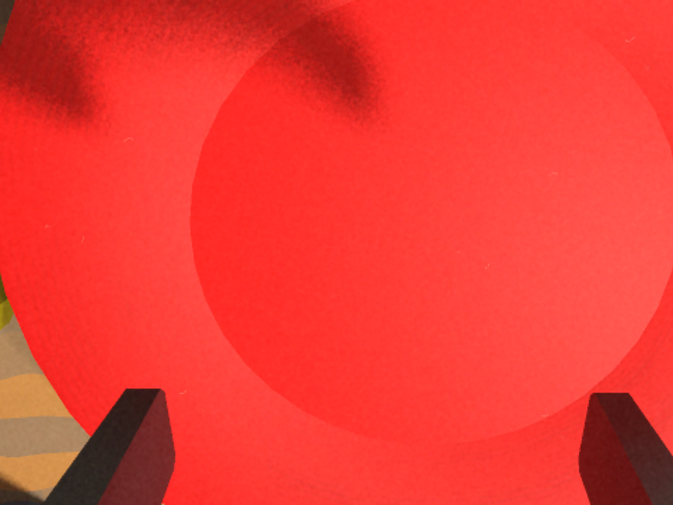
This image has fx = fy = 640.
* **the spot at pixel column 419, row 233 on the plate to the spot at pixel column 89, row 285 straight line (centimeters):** 10.7
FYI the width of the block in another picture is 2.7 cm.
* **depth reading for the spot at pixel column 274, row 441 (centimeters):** 23.3
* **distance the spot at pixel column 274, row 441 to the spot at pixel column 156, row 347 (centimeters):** 5.4
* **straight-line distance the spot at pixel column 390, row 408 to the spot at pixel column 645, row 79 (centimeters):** 13.5
